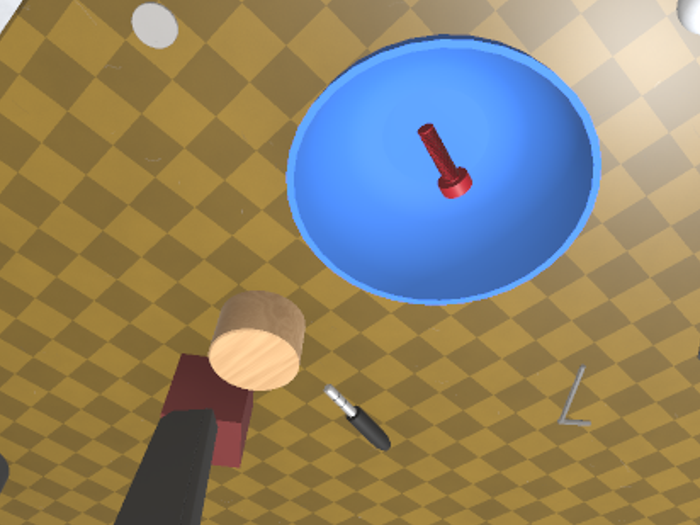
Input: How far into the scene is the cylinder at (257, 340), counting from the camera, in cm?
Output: 34.3 cm from the camera.
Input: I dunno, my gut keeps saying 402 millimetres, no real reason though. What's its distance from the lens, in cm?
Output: The depth is 34.3 cm.
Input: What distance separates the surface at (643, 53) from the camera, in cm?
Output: Approximately 26.5 cm.
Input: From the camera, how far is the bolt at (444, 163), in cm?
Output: Around 28.7 cm.
